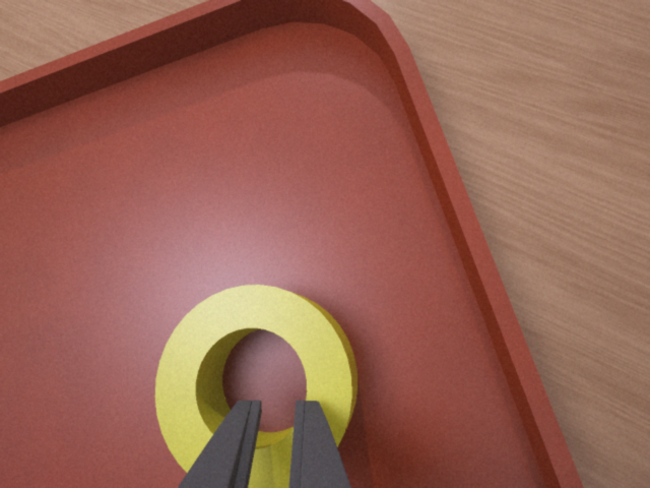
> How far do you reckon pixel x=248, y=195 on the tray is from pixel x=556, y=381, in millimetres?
about 114 mm
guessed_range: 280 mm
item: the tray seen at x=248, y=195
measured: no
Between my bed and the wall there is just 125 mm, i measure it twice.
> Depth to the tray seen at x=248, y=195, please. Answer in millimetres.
about 146 mm
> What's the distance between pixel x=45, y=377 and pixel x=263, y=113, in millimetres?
about 121 mm
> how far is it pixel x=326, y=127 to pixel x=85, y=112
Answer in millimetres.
about 98 mm
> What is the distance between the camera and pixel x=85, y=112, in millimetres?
about 164 mm
